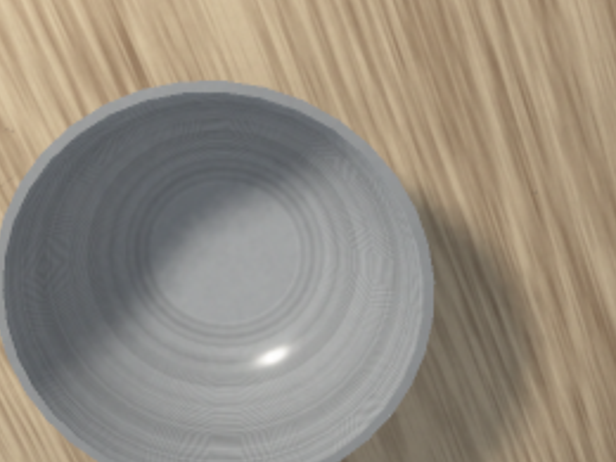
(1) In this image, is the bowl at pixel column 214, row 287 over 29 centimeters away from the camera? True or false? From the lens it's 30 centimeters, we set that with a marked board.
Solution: True
